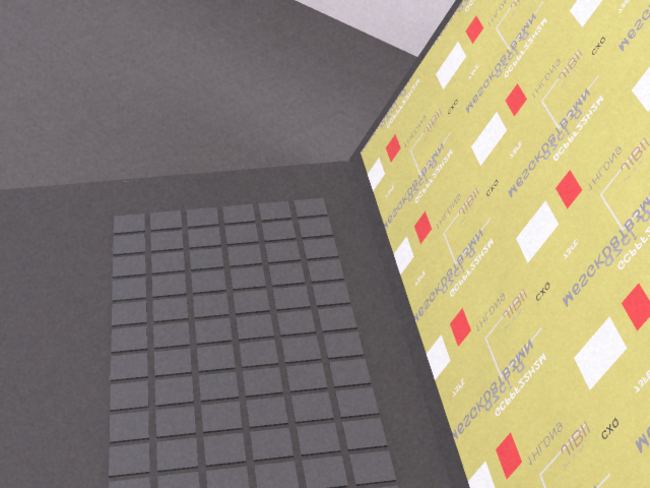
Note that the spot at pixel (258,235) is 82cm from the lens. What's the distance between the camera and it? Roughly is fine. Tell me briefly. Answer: 82cm from the camera.
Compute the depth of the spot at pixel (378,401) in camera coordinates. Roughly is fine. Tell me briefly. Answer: That's 68cm.
